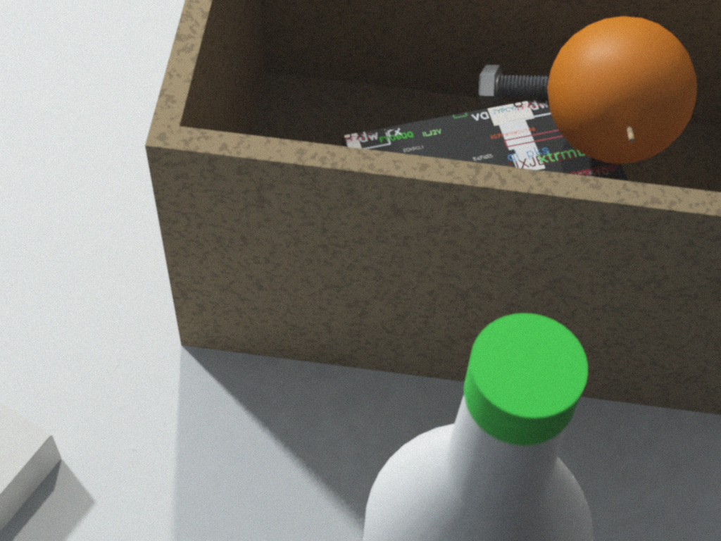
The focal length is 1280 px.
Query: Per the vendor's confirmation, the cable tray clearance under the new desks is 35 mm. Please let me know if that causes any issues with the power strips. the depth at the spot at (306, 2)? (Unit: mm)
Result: 709 mm
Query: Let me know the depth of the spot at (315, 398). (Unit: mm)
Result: 653 mm
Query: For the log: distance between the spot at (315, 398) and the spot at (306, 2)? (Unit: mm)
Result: 222 mm
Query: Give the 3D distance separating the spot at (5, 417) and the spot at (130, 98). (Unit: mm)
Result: 226 mm
